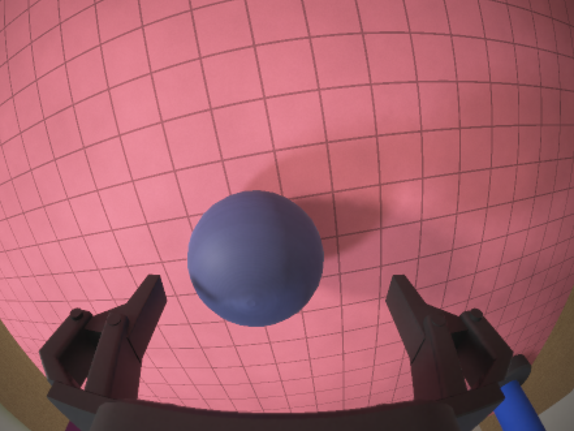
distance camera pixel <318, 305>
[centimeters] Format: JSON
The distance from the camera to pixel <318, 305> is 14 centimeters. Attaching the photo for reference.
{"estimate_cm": 14}
